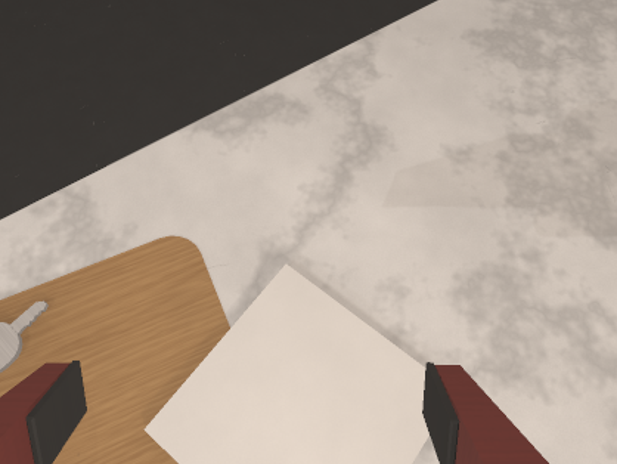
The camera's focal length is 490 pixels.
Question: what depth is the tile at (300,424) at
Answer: 22.6 centimetres

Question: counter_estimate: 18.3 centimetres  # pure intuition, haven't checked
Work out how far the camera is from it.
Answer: 22.6 centimetres

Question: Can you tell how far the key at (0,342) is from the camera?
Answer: 23.8 centimetres

